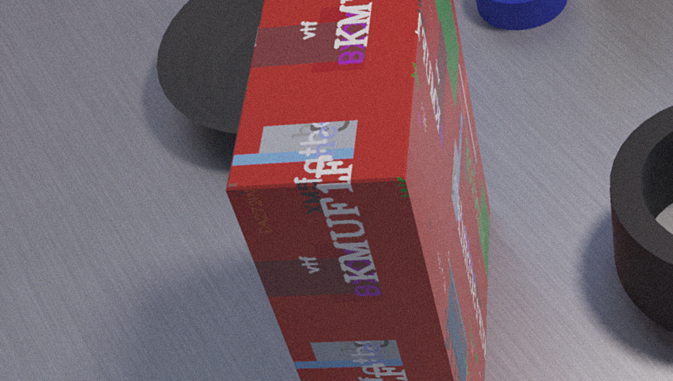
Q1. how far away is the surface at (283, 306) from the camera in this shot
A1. The camera is separated from the surface at (283, 306) by 45.4 centimeters.

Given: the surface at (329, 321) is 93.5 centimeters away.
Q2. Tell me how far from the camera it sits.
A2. The distance from the camera to the surface at (329, 321) is 93.5 centimeters.

